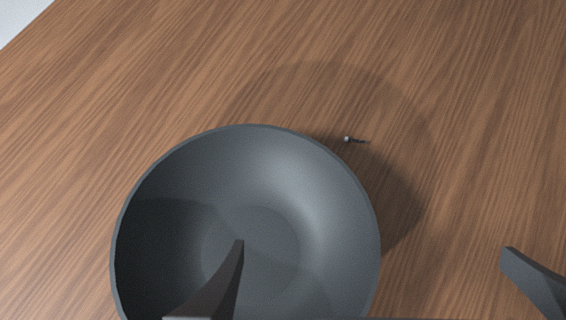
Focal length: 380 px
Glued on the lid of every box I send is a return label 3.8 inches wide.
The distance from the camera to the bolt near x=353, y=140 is 12.1 inches.
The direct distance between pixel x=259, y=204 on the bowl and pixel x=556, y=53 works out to 12 inches.
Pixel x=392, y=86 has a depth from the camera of 13.2 inches.
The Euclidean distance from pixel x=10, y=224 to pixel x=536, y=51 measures 18.2 inches.
